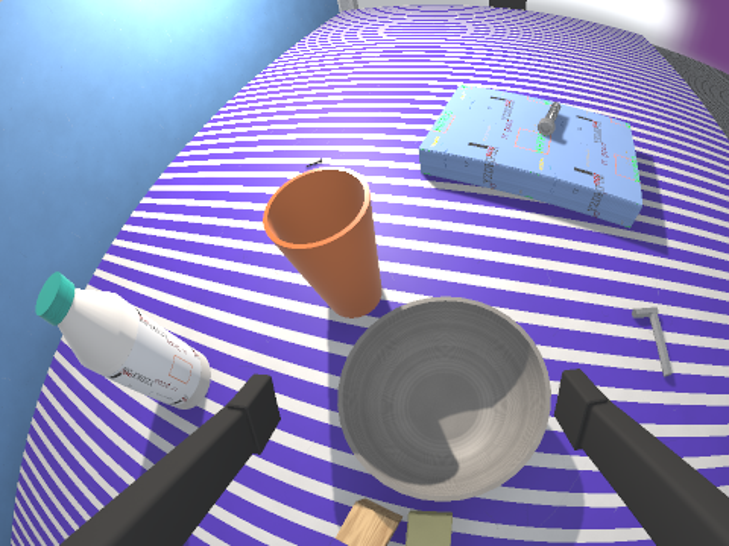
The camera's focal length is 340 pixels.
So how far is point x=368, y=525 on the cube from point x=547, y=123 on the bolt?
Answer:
About 37.8 centimeters.
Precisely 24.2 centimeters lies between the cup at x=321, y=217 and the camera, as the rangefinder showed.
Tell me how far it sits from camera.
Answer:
24.2 centimeters from the camera.
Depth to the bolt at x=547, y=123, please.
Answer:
The depth is 28.8 centimeters.
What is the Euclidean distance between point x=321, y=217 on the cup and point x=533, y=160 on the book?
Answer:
It comes to 20.9 centimeters.
